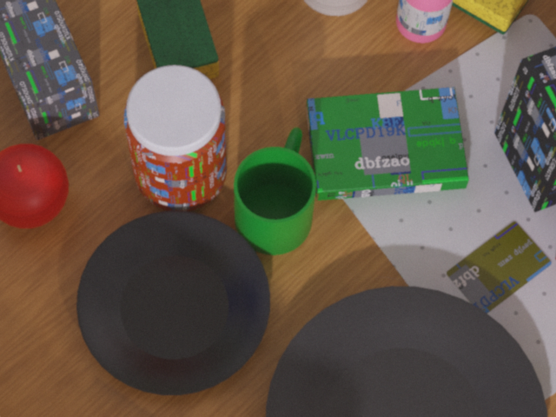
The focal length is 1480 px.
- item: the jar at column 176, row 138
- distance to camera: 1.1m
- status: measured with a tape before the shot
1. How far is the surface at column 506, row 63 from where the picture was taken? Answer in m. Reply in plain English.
The camera is 1.27m from the surface at column 506, row 63.
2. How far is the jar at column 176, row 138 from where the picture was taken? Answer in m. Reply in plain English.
The stated value is 1.1m.
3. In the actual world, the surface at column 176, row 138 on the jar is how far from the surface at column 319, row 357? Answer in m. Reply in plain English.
It comes to 0.21m.
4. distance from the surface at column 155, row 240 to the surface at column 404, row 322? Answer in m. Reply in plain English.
0.21m
